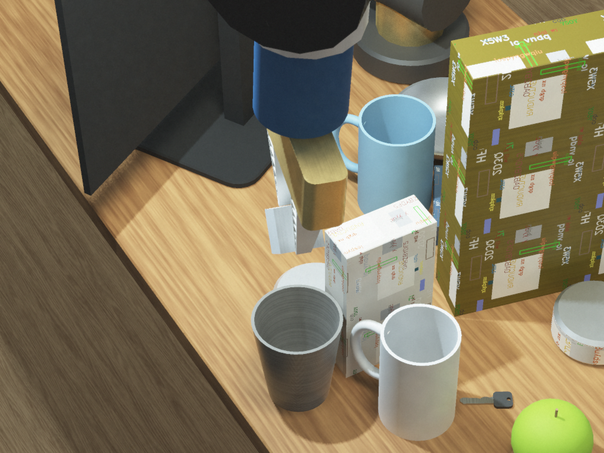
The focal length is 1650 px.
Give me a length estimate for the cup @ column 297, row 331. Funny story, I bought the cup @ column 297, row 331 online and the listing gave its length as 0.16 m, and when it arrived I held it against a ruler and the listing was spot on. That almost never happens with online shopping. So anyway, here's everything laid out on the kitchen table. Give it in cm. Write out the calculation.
Real size ~ 16.0 cm (as stated)
Answer: 16.0 cm
